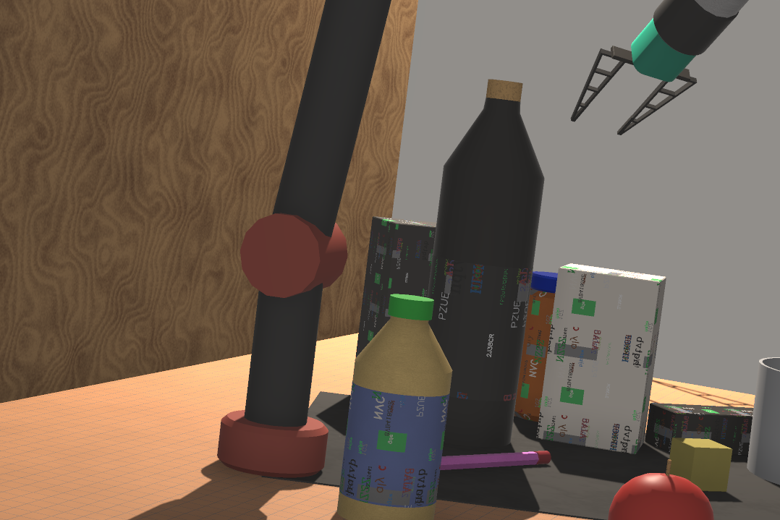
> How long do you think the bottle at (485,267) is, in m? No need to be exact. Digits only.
0.3
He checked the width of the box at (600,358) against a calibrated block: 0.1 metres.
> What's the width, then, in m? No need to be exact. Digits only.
0.1
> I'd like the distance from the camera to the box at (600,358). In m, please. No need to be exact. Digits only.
1.6
